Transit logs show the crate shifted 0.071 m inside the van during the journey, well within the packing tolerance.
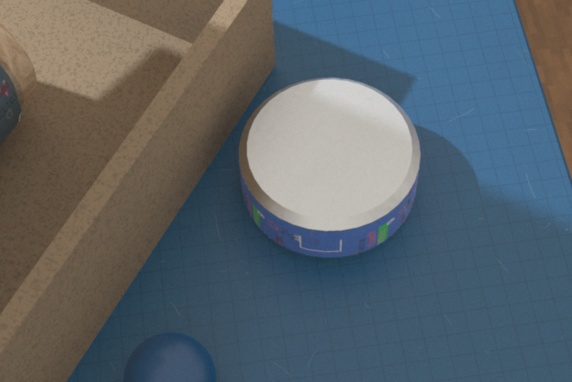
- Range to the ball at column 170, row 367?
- 0.468 m.
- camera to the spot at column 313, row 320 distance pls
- 0.52 m.
